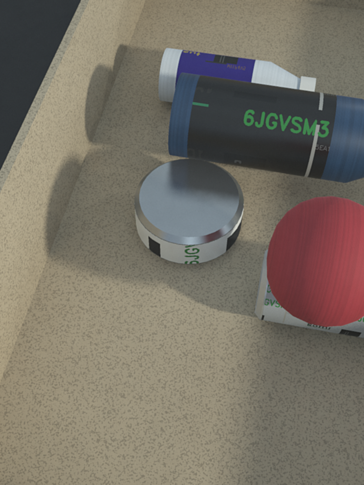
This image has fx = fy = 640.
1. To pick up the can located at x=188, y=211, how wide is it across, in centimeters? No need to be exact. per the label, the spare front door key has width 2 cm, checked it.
about 8 cm
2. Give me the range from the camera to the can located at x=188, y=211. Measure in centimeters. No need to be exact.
about 49 cm
